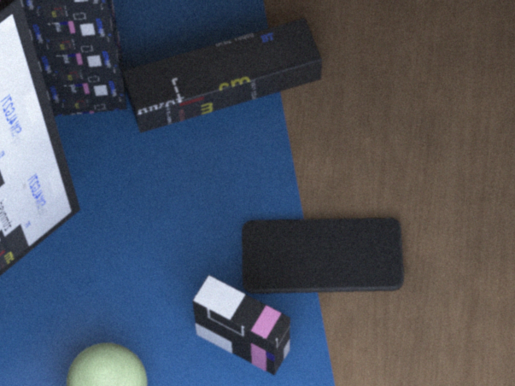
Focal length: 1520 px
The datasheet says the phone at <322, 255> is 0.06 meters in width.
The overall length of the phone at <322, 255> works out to 0.12 meters.
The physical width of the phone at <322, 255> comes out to 0.06 meters.
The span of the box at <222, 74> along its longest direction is 0.16 meters.
